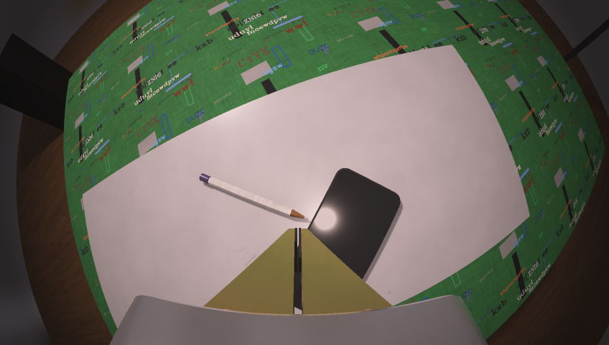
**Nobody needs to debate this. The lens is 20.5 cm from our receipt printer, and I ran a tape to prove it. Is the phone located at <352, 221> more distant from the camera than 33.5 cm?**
No.

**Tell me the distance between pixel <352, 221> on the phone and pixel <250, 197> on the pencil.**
About 10.9 cm.

